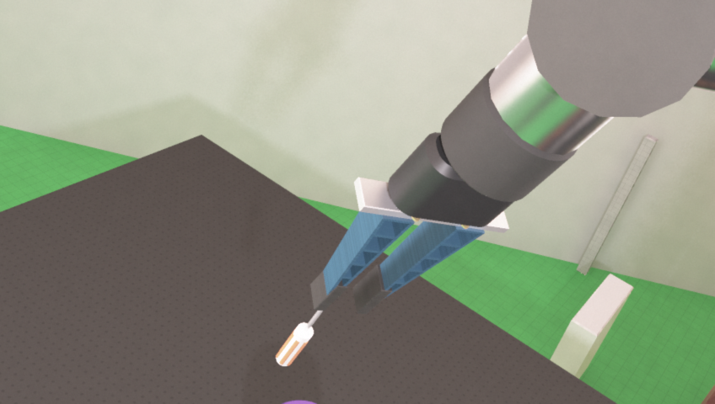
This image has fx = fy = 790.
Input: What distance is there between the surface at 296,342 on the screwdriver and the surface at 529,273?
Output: 245 cm
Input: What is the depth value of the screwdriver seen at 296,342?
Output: 58 cm
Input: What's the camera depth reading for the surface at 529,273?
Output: 293 cm
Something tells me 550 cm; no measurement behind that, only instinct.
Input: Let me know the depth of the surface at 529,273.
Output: 293 cm
